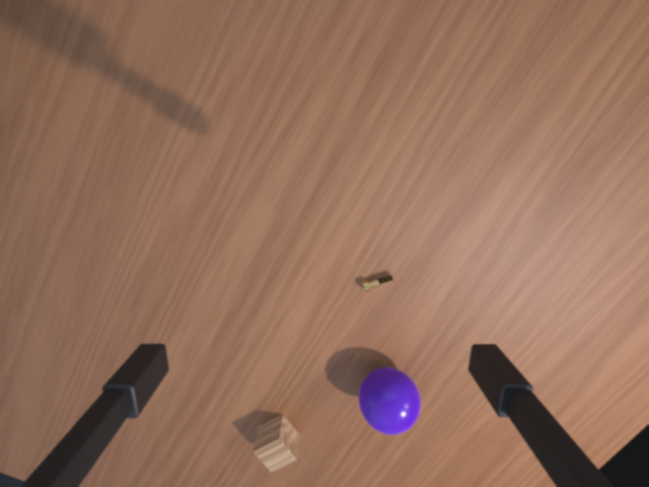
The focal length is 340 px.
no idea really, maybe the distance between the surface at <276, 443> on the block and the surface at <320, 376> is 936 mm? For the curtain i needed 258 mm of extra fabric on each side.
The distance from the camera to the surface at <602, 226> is 272 mm.
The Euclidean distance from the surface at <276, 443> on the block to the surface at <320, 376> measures 69 mm.
